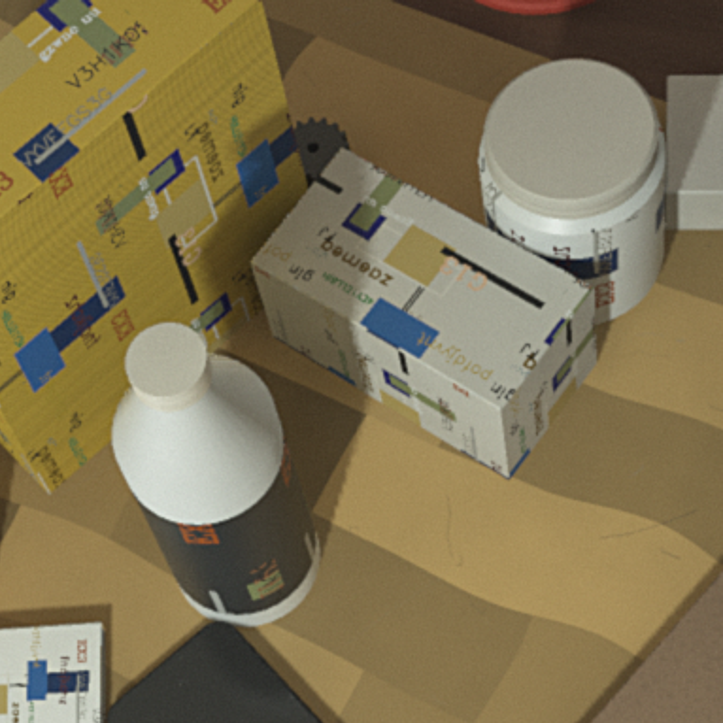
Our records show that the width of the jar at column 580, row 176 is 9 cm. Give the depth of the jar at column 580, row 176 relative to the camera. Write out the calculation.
Actual size = 9.0 cm (given)
Edges: (482, 191), (663, 191)
Apparent size = 663 − 482 = 181 px
Focal length ≈ 2300 px
Distance = focal length × actual size ÷ apparent size = 2300 × 9.0 ÷ 181 = 114.4 cm
